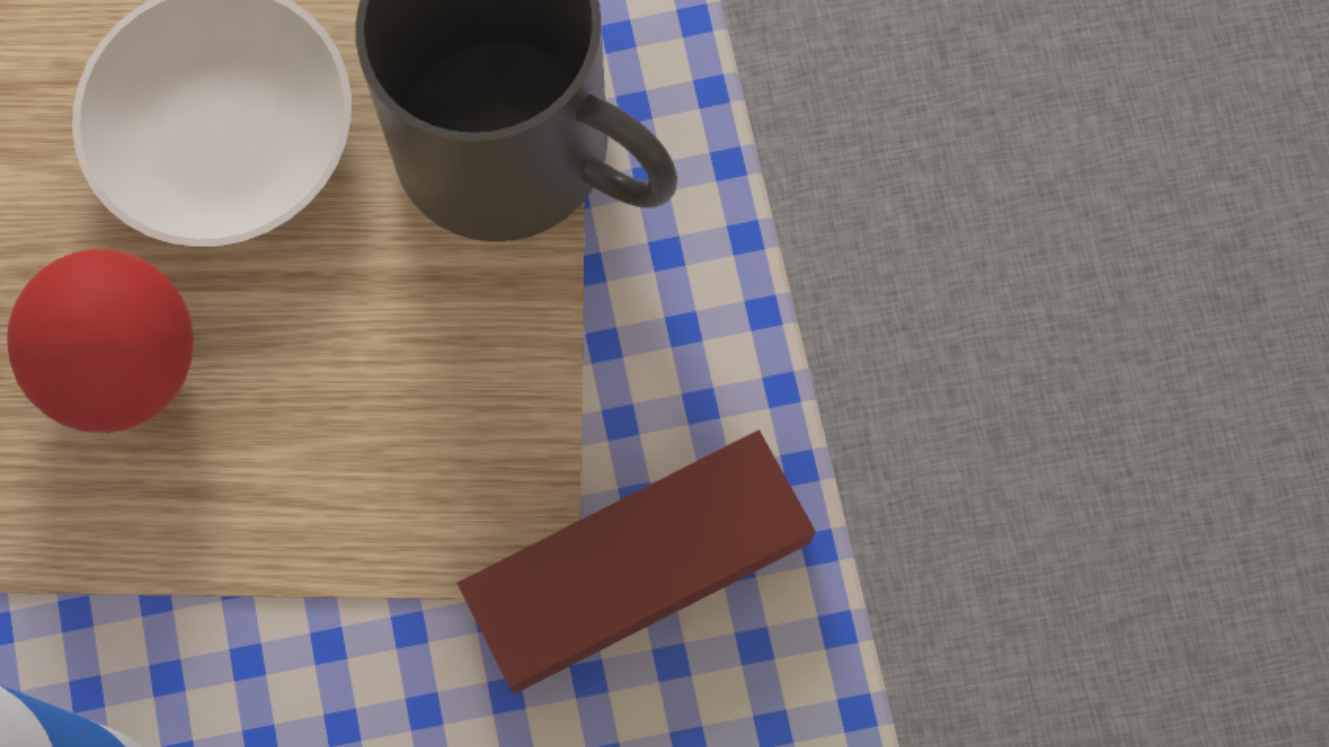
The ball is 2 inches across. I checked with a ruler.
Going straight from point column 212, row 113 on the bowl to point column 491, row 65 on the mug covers 3.4 inches.
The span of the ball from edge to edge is 2 inches.
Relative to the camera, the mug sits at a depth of 24.7 inches.
